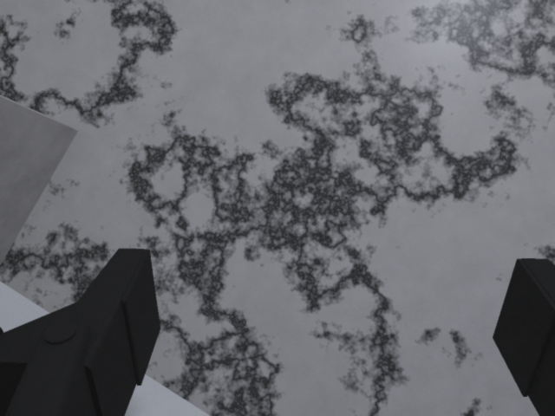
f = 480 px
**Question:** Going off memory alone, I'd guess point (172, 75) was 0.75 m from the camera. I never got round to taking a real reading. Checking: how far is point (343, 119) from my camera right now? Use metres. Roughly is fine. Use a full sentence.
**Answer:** The depth at point (343, 119) is 0.85 m.

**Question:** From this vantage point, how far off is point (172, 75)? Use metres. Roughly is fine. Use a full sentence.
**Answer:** The depth of point (172, 75) is 0.88 m.

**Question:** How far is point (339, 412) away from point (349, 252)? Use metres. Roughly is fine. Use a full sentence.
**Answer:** In the real scene, point (339, 412) and point (349, 252) are separated by 0.27 m, point to point.

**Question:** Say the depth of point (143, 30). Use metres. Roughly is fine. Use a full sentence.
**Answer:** The camera sees point (143, 30) at a depth of 0.89 m.

